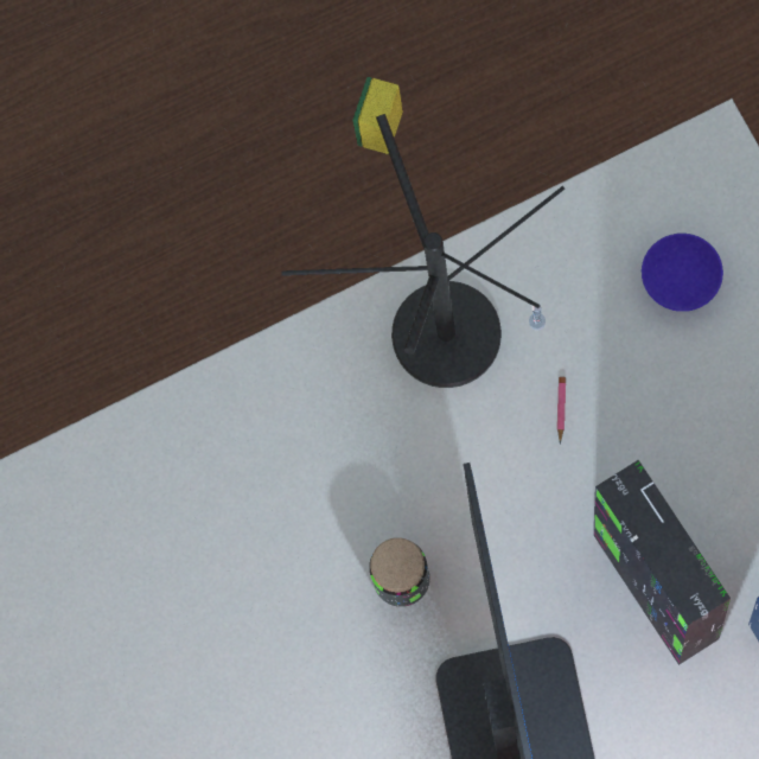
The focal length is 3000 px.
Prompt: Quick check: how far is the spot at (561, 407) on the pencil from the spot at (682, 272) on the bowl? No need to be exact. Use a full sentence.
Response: The segment joining the spot at (561, 407) on the pencil and the spot at (682, 272) on the bowl has a length of 0.2m.

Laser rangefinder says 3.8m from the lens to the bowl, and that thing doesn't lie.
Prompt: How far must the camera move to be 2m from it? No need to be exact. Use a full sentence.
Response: Going by the figure you gave, it's 1.8m.

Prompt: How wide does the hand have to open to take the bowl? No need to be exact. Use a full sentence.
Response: The span of the bowl from edge to edge is 0.1m.

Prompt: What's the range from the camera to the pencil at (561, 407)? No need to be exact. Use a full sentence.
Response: Measured from the camera, the pencil at (561, 407) is 3.7m away.

